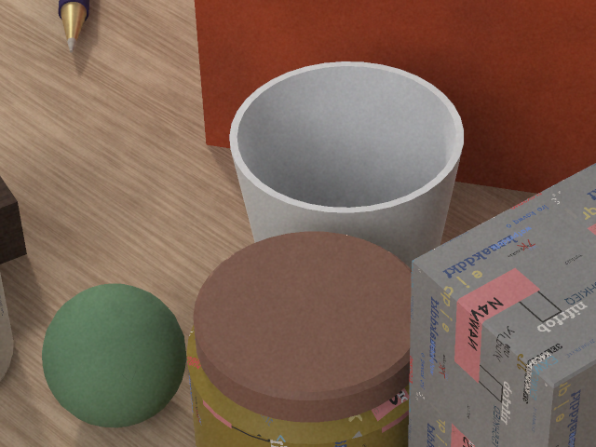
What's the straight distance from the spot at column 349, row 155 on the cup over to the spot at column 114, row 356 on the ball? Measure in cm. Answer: 14.1 centimetres.
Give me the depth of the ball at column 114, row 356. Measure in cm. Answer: 70 centimetres.
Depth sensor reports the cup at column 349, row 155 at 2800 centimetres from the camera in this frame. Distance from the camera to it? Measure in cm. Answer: About 77.3 centimetres, going by the photo. Is 2800 centimetres a typo?
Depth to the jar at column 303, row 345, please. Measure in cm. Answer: 62.7 centimetres.
